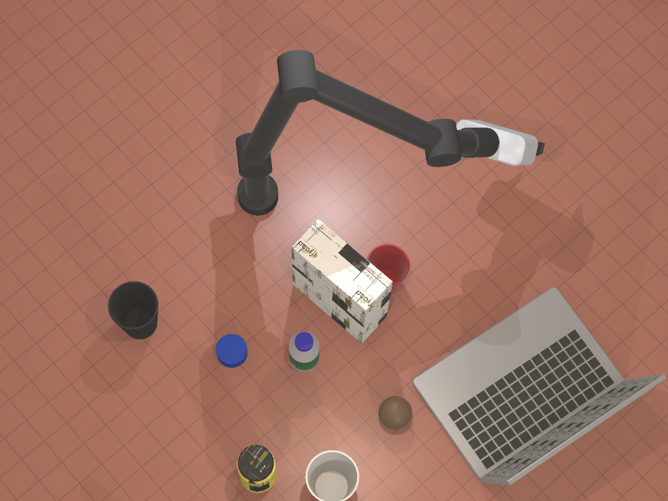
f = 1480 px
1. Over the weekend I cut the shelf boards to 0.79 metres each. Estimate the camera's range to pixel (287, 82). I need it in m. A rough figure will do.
2.1
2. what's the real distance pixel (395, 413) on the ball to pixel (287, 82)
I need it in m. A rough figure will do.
0.6
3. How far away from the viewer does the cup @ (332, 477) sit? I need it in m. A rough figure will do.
2.4
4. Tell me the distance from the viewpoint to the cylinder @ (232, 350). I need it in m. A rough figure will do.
2.5
